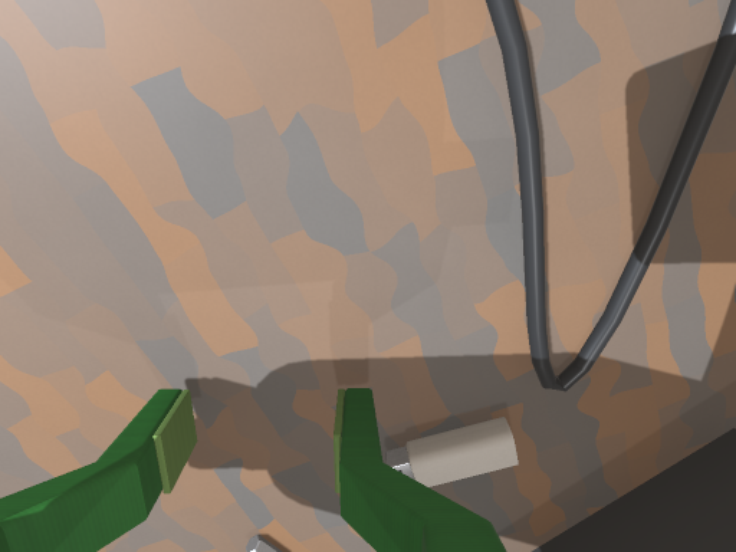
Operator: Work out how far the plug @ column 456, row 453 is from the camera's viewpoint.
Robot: around 13.7 cm
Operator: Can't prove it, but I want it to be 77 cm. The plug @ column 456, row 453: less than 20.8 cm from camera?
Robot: yes
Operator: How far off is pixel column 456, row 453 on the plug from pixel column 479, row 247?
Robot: around 6.1 cm
